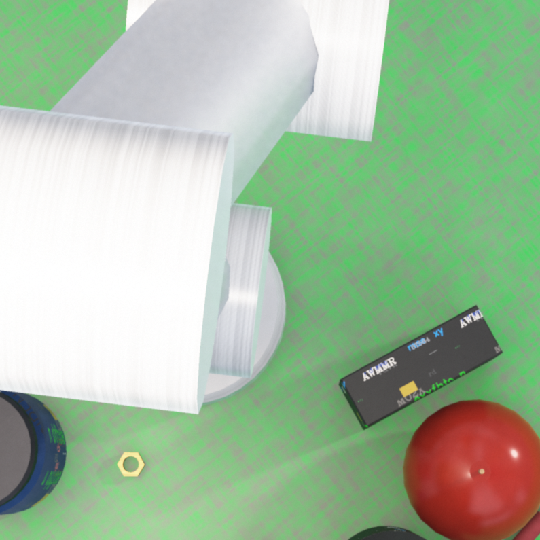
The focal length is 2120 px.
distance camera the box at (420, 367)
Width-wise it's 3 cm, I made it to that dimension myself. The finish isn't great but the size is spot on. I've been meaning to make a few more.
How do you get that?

Actual span = 3.0 cm (given)
Edges: (406, 343), (433, 391)
Span in the image = sqrt((433 - 406)^2 + (391 - 343)^2) = 55 px
Depth = focal length * actual span / span in the image = 2120 * 3.0 / 55 = 115.6 cm
